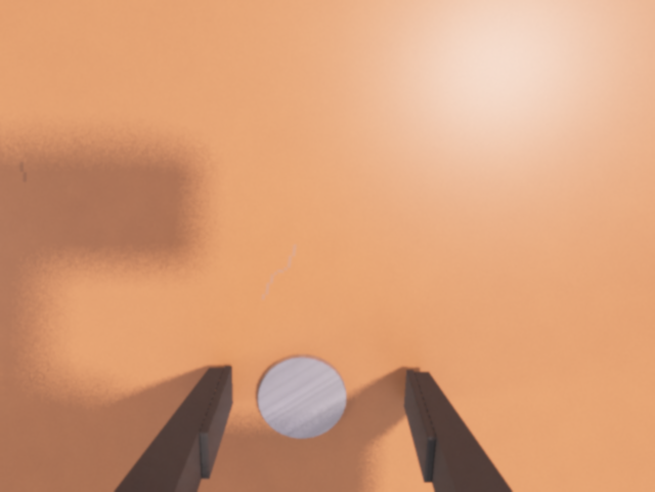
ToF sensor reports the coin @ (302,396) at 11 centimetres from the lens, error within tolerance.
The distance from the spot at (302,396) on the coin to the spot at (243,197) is 4.5 centimetres.
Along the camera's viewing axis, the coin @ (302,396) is 11 centimetres out.
